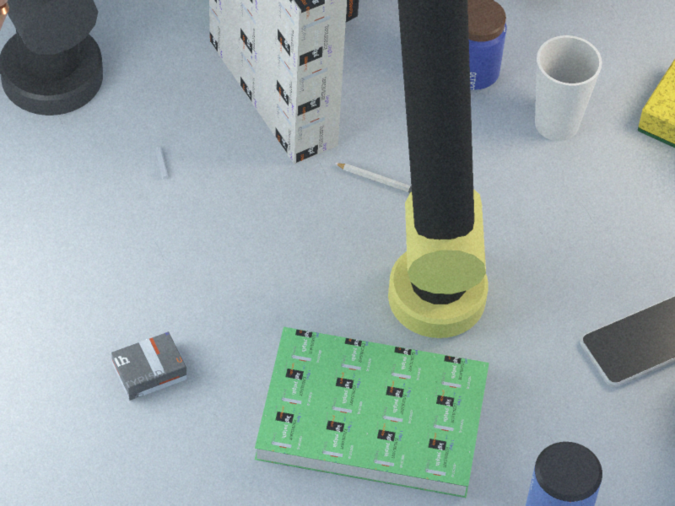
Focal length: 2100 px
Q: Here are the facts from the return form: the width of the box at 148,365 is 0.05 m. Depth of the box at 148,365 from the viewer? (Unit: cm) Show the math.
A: Real size ≈ 5.0 cm, as given
Edge pixels: (118, 377), (179, 354)
Size in pixels = sqrt((179 - 118)^2 + (377 - 354)^2) = 65 px
Distance from the camera = focal length * real size / size in pixels = 2100 * 5.0 / 65 = 161.5 cm
